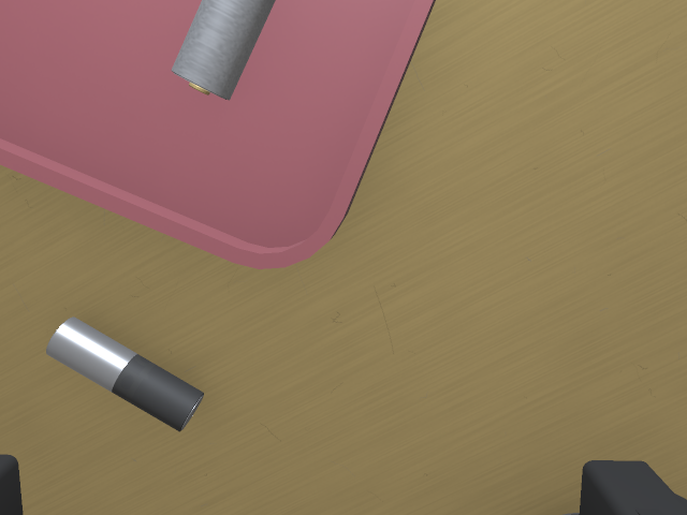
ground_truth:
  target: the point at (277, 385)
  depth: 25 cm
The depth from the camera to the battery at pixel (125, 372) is 23.7 cm.
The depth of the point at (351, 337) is 24.4 cm.
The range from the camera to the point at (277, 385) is 25 cm.
